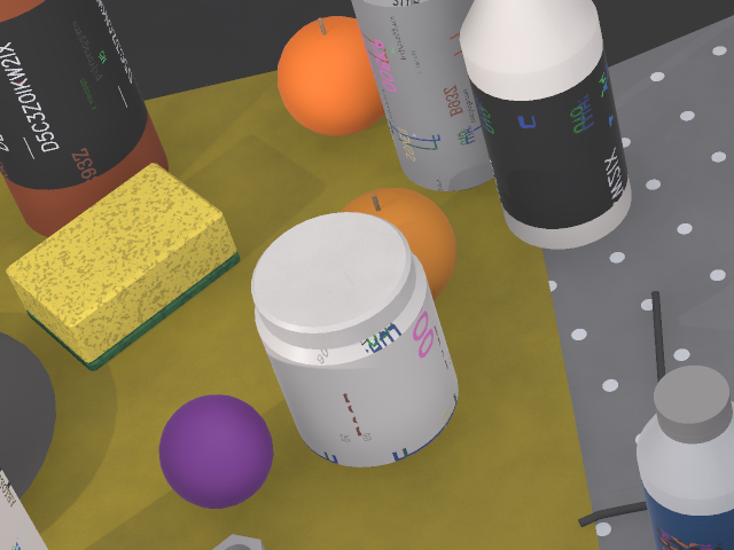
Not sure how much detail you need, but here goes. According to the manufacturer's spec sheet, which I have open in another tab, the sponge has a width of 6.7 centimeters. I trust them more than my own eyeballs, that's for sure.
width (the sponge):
6.7 centimeters
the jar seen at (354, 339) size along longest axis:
11 centimeters
